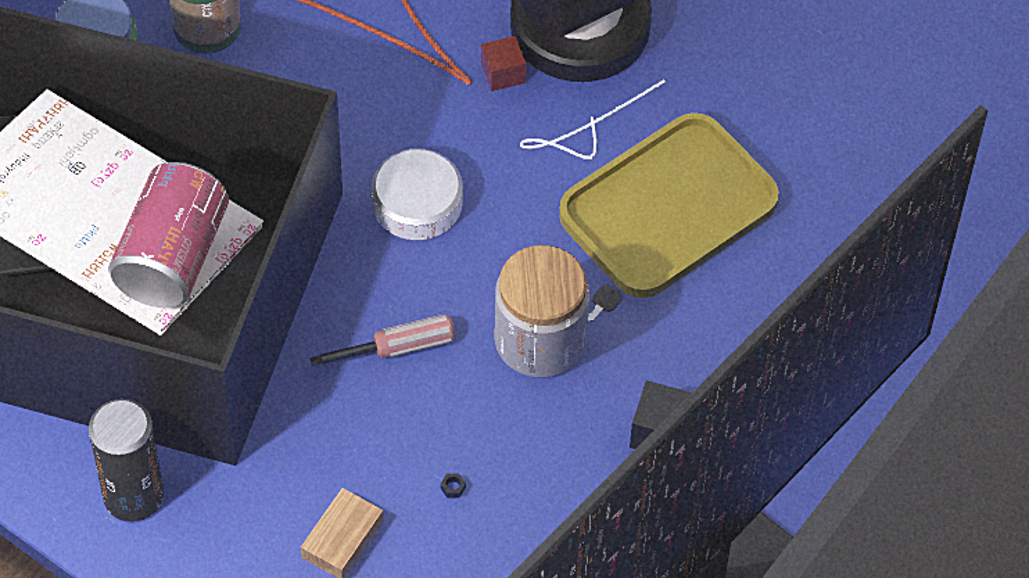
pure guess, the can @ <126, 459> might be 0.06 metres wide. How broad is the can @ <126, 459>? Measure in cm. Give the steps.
Distance ≈ 252.9 cm
Edges: (95, 466), (157, 454)
Size in the image = √((157 - 95)² + (466 - 454)²) = 63 px
Focal length ≈ 2980 px
Actual size = distance × size in the image / focal length = 252.9 × 63 / 2980 = 5.3 cm
